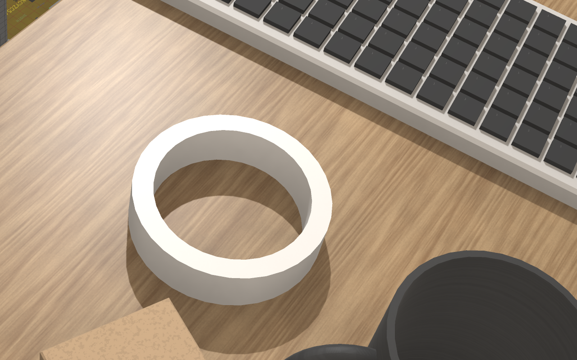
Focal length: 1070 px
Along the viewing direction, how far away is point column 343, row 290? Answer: 51.7 cm.
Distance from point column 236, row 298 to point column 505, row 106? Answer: 19.5 cm.
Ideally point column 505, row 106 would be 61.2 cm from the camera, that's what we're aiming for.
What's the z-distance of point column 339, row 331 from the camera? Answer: 50.3 cm.
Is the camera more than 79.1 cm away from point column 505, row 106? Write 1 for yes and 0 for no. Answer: 0
